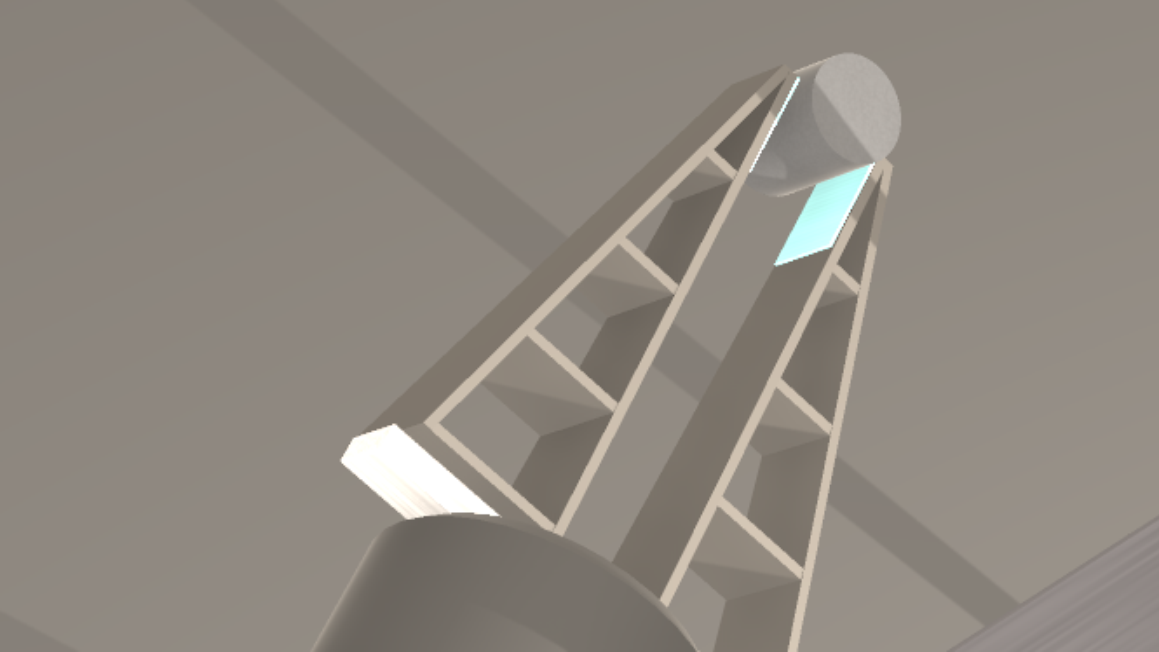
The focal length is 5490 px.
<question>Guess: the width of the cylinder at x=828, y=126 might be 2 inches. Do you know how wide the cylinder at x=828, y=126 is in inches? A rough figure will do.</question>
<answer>Around 1 inch, I'd say.</answer>
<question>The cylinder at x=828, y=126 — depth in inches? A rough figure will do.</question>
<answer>The cylinder at x=828, y=126 sits about 39 inches away.</answer>
